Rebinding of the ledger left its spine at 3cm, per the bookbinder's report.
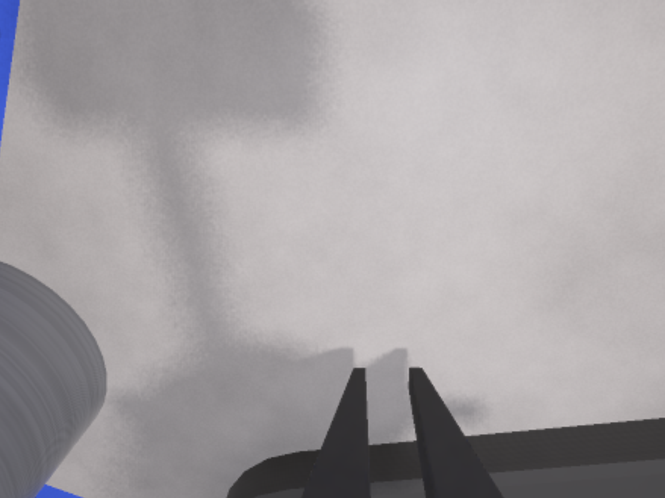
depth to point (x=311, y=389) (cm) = 17.4
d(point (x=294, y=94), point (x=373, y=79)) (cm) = 2.3
